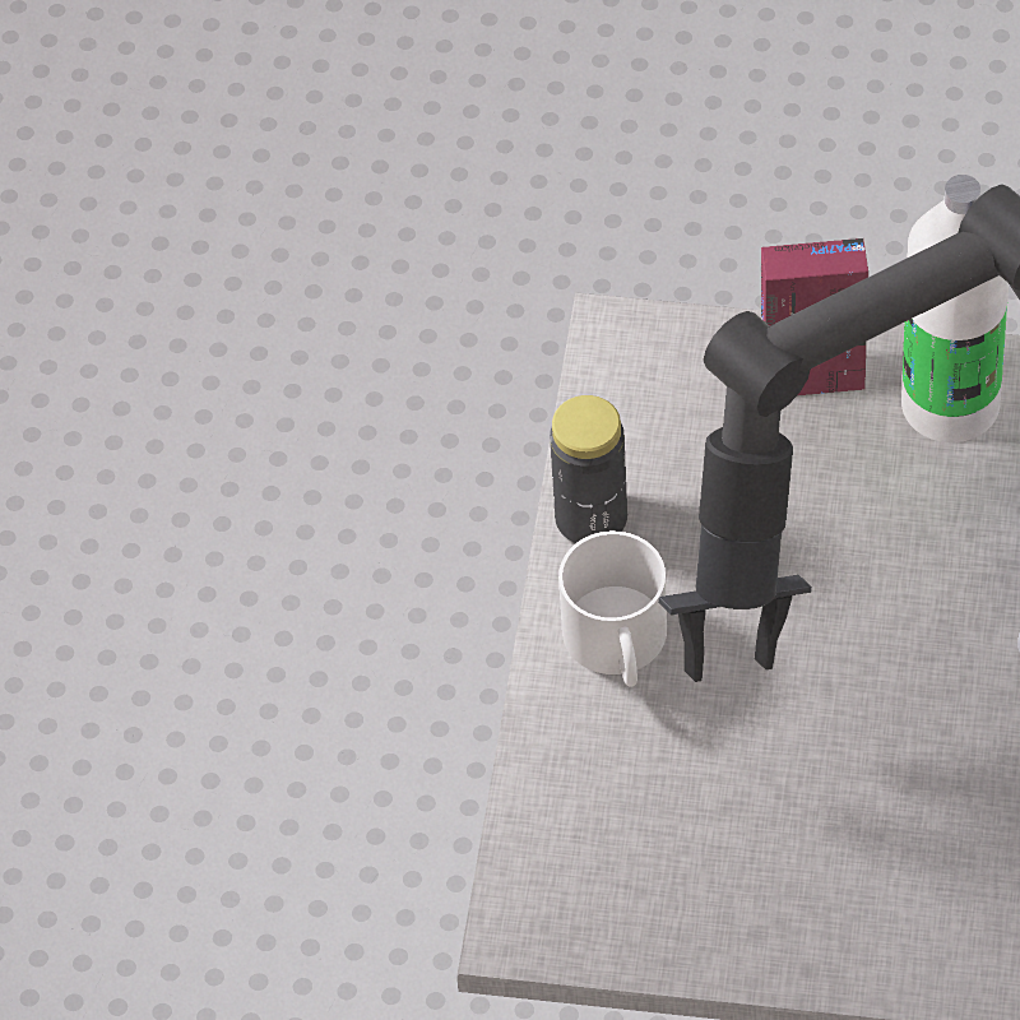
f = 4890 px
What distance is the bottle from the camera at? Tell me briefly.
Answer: Around 419 cm.
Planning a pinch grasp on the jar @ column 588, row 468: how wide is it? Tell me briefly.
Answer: Maybe 6 cm.
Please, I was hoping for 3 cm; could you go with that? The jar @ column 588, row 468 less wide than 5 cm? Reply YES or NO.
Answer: NO.
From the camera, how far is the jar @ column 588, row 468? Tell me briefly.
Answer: 416 cm.
